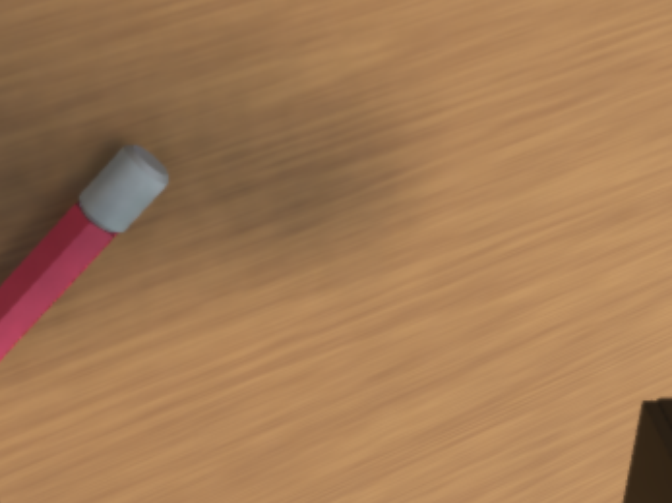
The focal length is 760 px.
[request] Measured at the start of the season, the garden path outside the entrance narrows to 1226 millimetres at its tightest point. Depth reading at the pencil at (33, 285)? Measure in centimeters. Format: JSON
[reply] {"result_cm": 12.2}
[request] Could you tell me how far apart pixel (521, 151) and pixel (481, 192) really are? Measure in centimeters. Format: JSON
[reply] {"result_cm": 1.2}
